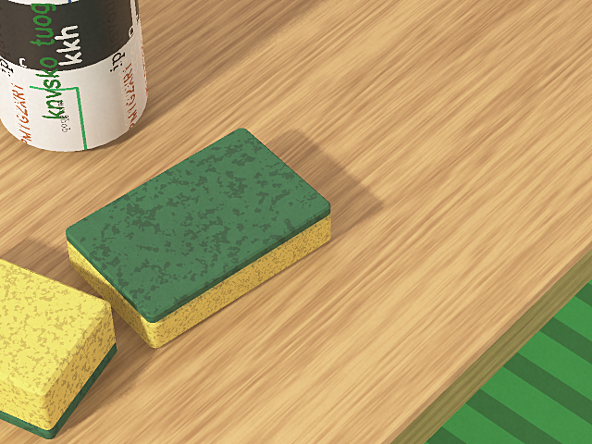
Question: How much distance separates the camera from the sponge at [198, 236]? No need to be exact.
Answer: around 83 cm

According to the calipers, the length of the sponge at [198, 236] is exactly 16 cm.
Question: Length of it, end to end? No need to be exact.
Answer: 16 cm

